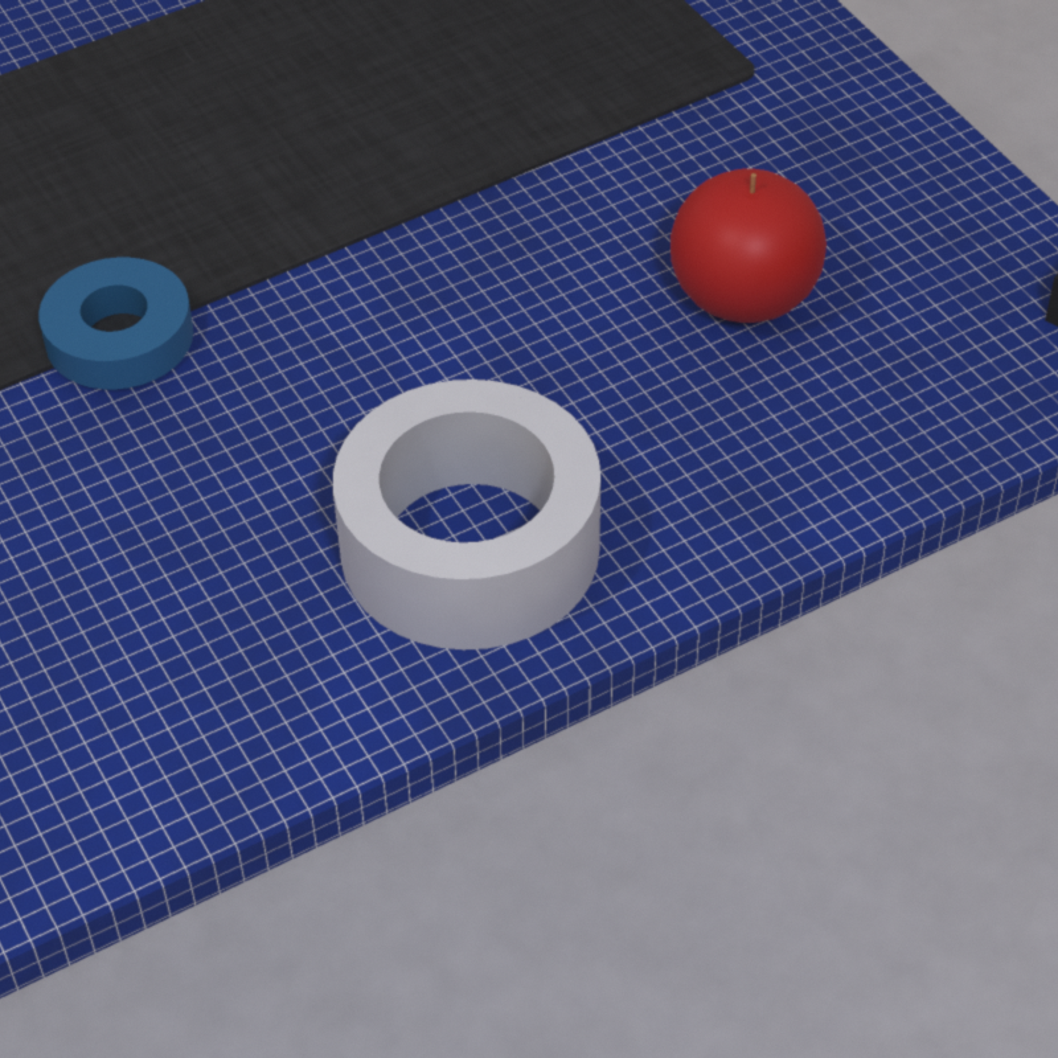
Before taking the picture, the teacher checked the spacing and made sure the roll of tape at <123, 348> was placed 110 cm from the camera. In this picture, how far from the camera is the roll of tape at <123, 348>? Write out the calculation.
Depth ~ 110.0 cm (your figure)
So the depth is 110.0 cm.
